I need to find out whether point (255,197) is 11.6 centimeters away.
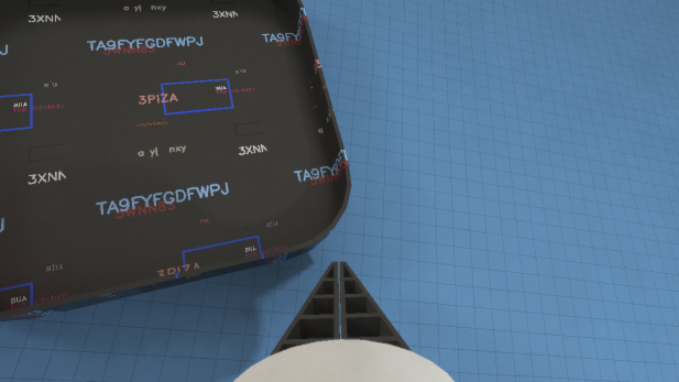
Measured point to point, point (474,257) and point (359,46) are 17.9 centimeters apart.
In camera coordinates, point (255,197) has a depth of 20.6 centimeters.
